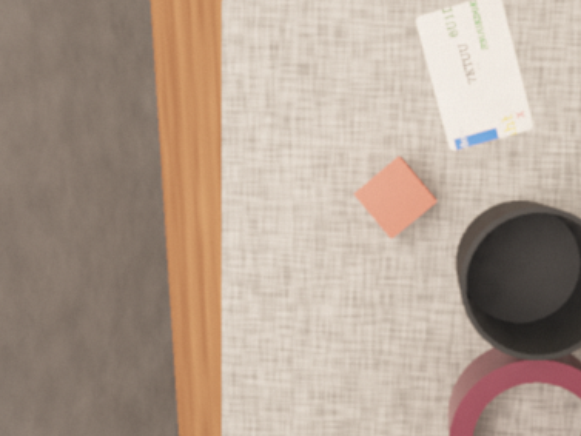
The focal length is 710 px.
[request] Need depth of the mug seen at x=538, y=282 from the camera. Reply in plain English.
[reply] Relative to the camera, the mug seen at x=538, y=282 sits at a depth of 43.2 cm.
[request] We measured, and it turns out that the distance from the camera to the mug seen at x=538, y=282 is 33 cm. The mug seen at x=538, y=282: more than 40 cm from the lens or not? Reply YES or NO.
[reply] NO.
